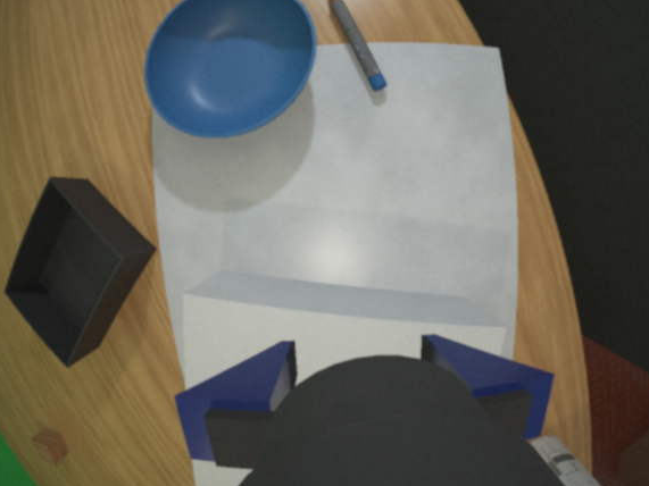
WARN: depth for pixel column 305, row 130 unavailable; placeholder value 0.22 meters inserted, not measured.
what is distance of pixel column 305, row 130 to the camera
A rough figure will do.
The depth is 0.28 meters.
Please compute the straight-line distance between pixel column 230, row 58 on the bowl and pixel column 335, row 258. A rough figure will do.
Roughly 0.2 meters in a straight line.
